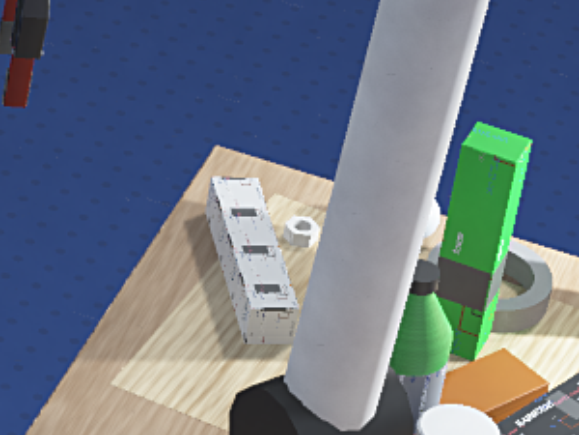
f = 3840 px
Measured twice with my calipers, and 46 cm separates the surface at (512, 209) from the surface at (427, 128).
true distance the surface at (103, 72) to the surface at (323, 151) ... 29 cm
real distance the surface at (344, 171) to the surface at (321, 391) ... 18 cm
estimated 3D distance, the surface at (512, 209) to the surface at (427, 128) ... 46 cm
